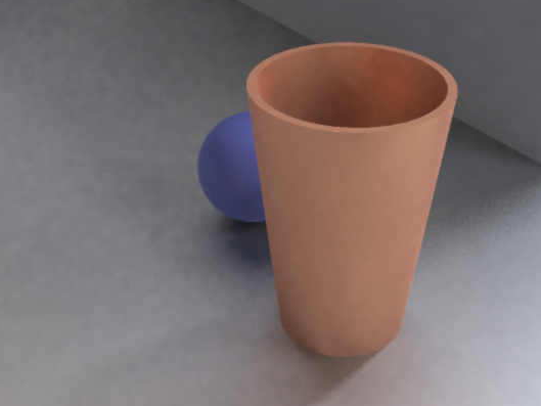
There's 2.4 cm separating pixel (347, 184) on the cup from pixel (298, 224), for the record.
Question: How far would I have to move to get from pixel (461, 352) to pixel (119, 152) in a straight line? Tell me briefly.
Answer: Straight line: 19.6 cm.

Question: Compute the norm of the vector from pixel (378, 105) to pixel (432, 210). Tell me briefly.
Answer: I get 9 cm.

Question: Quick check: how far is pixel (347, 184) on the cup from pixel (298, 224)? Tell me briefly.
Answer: No need to estimate: it's 2.4 cm.

